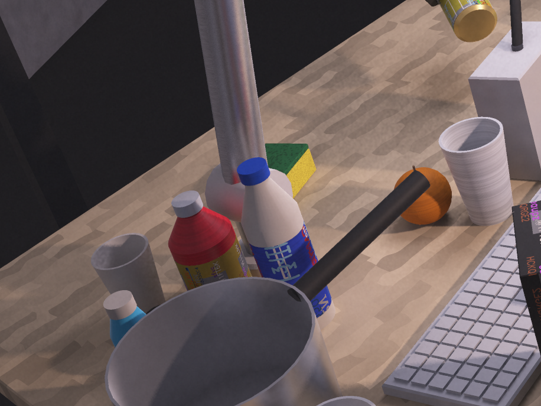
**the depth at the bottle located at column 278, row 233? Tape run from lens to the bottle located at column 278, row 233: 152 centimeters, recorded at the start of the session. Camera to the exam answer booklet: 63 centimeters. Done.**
The stated value is 152 centimeters.

